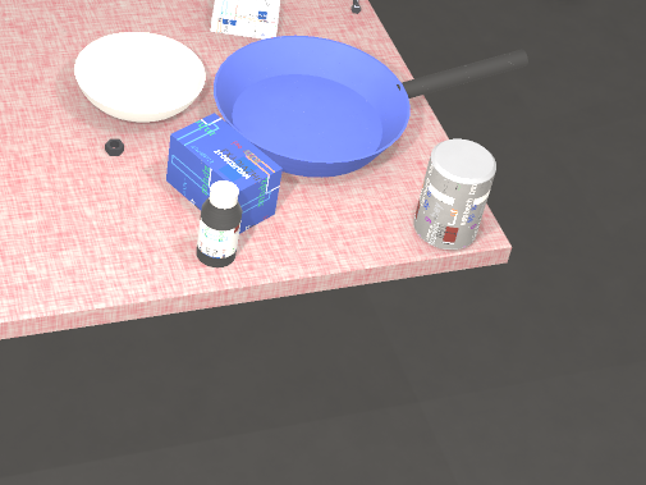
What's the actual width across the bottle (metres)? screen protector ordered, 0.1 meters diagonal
Somewhere near 0.04 meters.
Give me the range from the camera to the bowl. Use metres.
It's about 1.82 meters away.
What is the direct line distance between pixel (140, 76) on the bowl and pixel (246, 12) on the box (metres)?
0.18 meters or so.
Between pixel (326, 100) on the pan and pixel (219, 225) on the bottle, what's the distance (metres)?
Around 0.34 meters, point to point.
